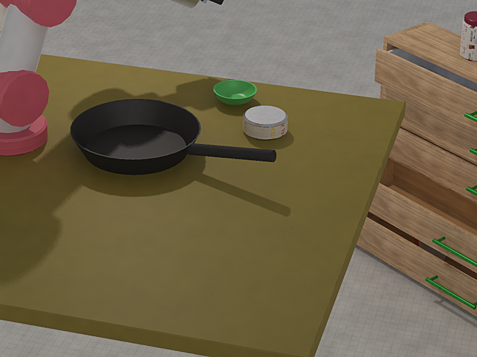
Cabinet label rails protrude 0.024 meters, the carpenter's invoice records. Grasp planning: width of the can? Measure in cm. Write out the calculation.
Depth ≈ 266.7 cm
Endpoints: (243, 123), (287, 123)
Apparent size = 287 - 243 = 44 px
Focal length ≈ 1420 px
Physical size = depth · apparent size / focal length = 266.7 · 44 / 1420 = 8.3 cm
